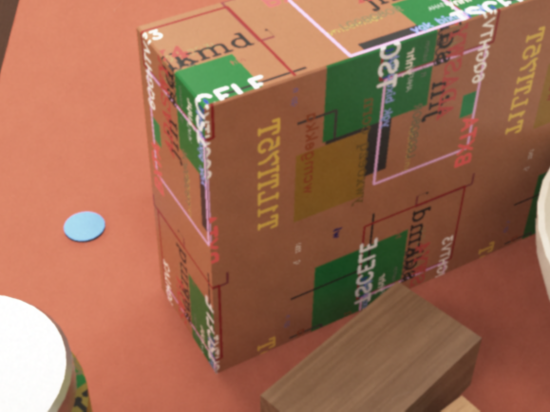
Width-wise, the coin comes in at 23 millimetres.
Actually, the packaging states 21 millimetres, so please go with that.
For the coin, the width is 21 millimetres.
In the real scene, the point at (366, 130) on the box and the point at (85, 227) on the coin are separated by 180 millimetres, point to point.
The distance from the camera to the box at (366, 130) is 377 millimetres.
